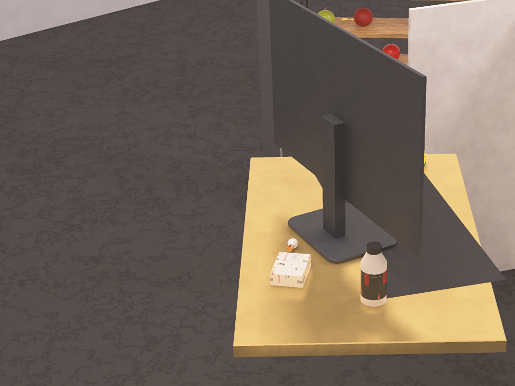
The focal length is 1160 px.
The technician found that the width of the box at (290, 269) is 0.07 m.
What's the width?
0.07 m
